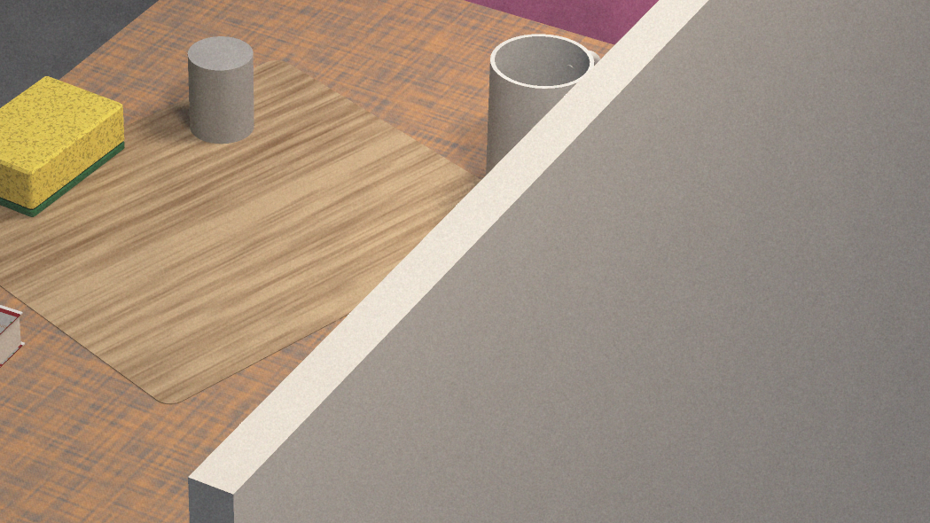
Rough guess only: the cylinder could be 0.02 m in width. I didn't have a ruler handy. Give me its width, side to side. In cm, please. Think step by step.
Distance from the camera ≈ 221.7 cm
Endpoints: (189, 90), (253, 89)
Size in pixels = sqrt((253 - 189)^2 + (90 - 89)^2) = 64 px
Focal length ≈ 3080 px
Physical size = distance from the camera * size in pixels / focal length = 221.7 * 64 / 3080 = 4.6 cm
